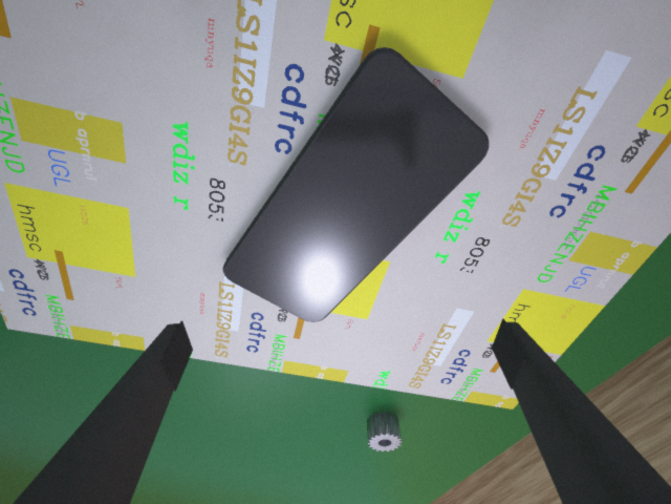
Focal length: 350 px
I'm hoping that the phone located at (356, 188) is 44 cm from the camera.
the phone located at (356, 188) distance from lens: 18.3 cm
